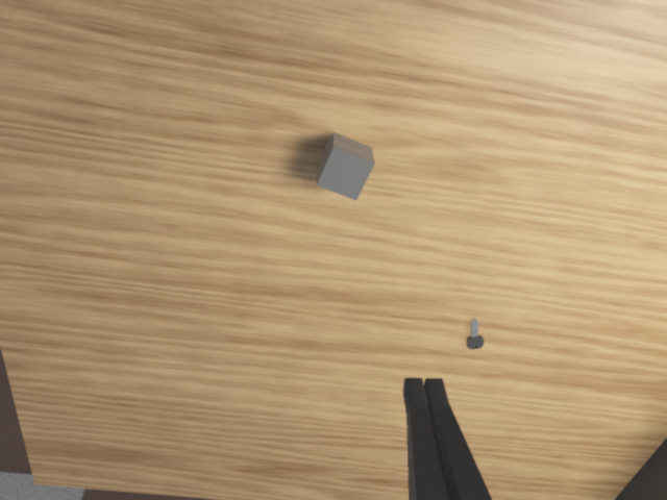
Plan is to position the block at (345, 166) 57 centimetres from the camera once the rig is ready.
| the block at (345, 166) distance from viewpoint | 41.5 centimetres |
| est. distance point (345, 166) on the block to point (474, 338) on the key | 28 centimetres |
